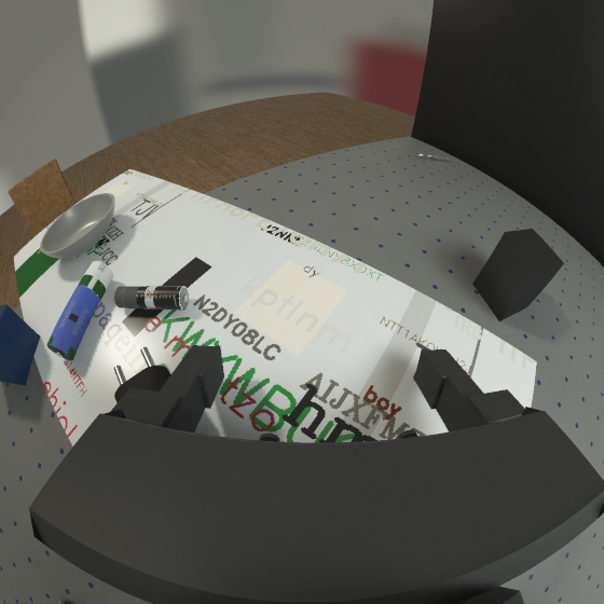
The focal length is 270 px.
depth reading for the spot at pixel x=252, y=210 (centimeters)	21
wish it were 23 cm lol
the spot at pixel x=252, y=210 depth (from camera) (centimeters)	21
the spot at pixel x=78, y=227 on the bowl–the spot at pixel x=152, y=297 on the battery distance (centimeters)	18
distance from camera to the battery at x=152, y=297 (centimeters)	14
